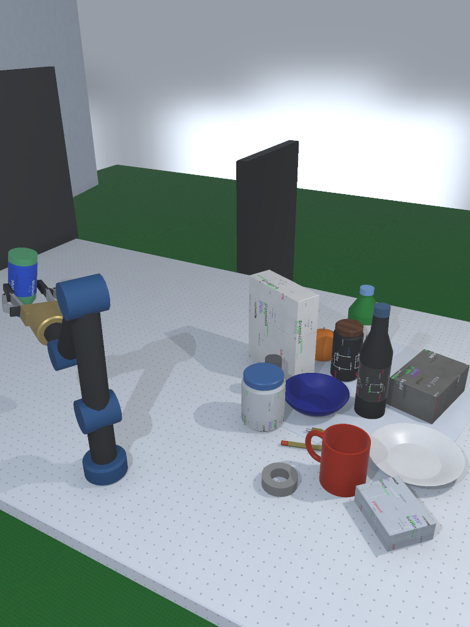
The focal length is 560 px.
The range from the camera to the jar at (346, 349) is 116.9 centimeters.
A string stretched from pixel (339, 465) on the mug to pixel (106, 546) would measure 37.5 centimeters.
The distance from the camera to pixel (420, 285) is 367.2 centimeters.
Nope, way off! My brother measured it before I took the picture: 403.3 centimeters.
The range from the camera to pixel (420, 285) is 403.3 centimeters.
